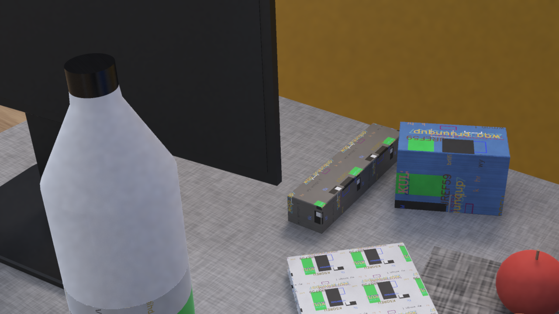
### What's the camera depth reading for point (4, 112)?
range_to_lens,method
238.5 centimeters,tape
I'll go with the given 238.5 centimeters.

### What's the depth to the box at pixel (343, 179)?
The camera is 83.6 centimeters from the box at pixel (343, 179).

